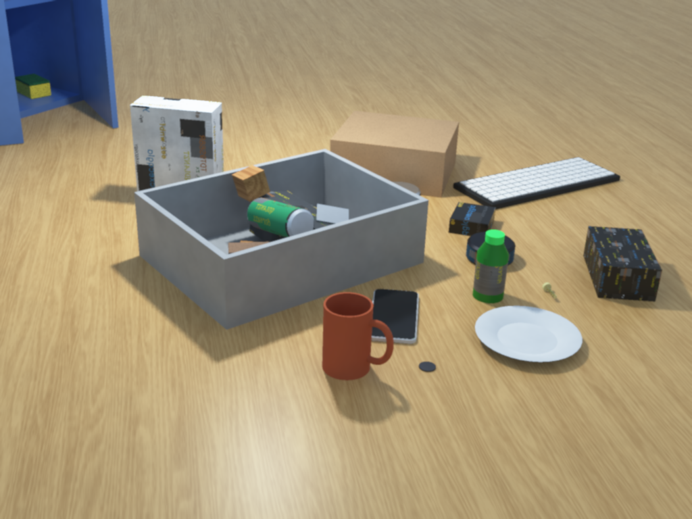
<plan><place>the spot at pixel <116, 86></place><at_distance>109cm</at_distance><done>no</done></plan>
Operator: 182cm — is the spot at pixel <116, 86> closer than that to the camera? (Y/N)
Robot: N
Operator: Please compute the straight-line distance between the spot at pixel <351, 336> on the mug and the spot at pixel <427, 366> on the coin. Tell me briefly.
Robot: About 14cm apart.
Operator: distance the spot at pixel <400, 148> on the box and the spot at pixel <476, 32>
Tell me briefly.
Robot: Close to 158cm.
